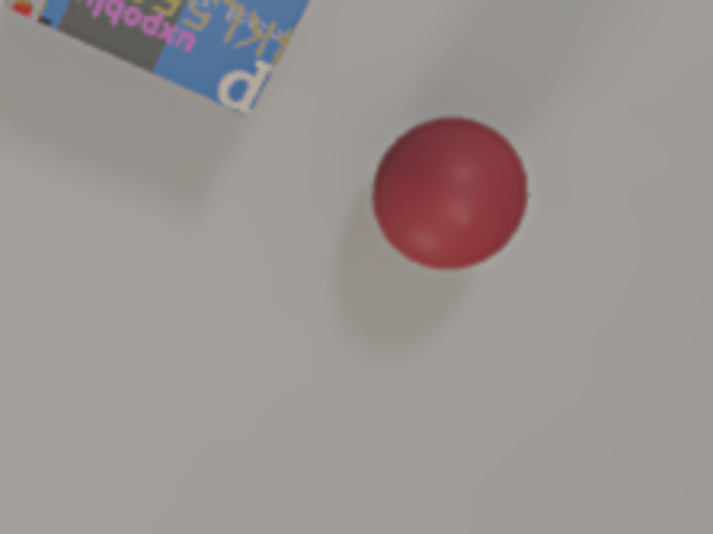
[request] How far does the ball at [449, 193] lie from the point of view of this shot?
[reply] That's 35.9cm.
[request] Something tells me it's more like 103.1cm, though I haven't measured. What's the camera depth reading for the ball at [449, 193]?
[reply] 35.9cm from the camera.
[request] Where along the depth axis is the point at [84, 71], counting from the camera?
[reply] The point at [84, 71] sits about 36.6cm away.
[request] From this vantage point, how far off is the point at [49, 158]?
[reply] Somewhere near 37.6cm.
